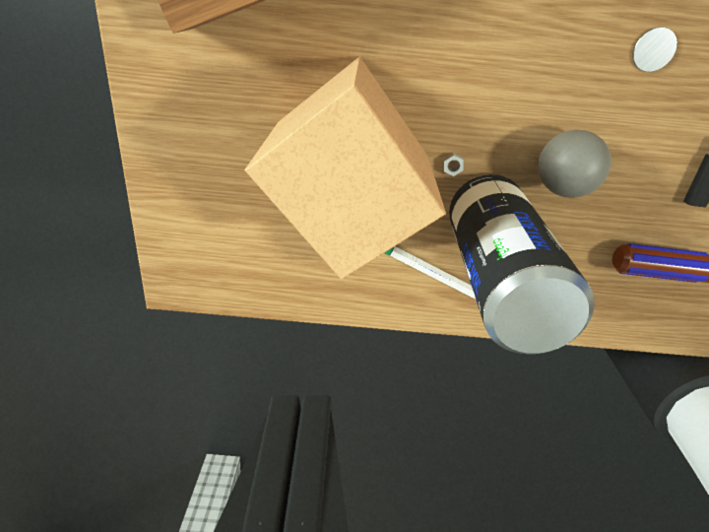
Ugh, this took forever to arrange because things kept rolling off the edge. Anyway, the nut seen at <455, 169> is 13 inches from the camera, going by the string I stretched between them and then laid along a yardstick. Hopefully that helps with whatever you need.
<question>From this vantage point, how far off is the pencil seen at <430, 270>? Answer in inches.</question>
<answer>14.4</answer>
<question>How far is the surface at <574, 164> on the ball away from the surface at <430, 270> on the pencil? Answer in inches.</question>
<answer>4.9</answer>
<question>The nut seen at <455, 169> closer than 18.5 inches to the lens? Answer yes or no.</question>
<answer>yes</answer>
